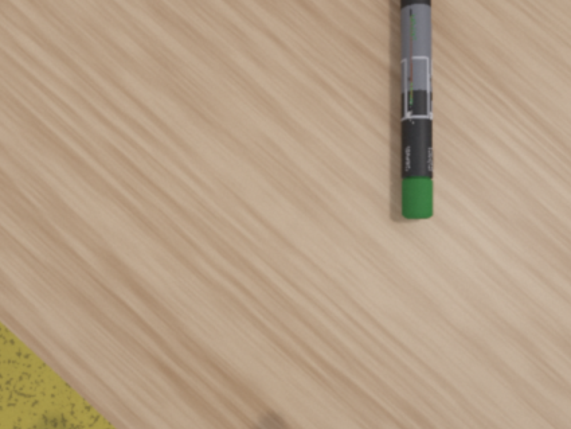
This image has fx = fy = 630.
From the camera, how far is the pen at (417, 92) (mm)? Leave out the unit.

195

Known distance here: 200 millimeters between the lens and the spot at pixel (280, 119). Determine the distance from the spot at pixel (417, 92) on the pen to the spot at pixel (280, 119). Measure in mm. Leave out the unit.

43

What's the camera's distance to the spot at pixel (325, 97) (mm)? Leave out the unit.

202

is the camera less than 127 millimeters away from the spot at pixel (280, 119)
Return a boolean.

false

